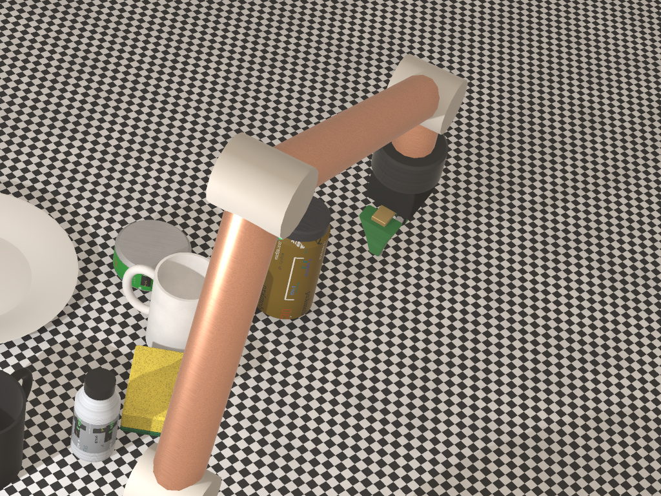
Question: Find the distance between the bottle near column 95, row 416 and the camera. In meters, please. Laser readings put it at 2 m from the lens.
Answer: 2

